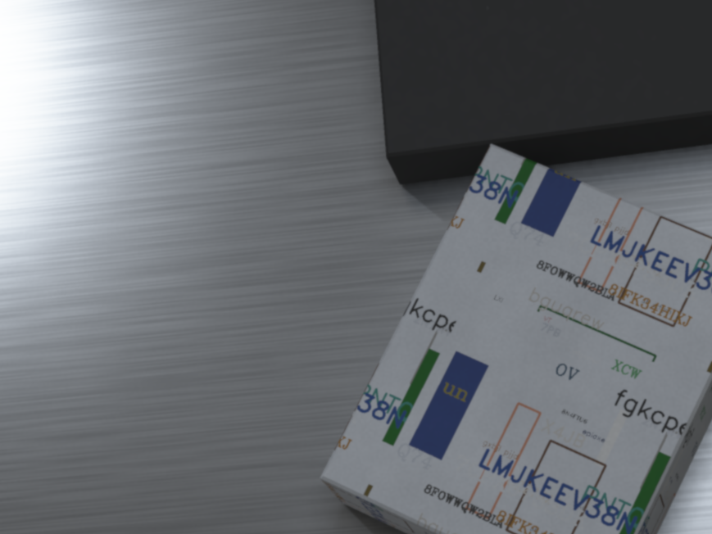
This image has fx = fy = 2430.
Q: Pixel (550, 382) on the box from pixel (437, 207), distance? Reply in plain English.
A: Roughly 7.3 centimetres.
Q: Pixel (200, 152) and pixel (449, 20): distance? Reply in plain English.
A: Somewhere around 8 centimetres.
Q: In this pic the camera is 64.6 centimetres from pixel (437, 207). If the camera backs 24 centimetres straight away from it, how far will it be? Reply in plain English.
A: Going by the figure you gave, it's 88.6 centimetres.
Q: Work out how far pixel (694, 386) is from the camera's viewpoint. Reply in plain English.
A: That's 58.7 centimetres.
